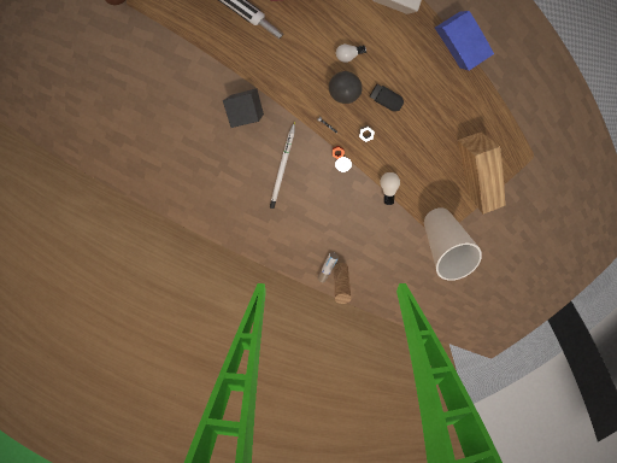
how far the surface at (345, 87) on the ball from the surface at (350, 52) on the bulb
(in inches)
2 in
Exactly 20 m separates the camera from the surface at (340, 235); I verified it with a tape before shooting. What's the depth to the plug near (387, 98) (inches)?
14 in
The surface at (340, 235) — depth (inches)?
That 20 m doesn't fit this picture. I'd estimate 20 in.
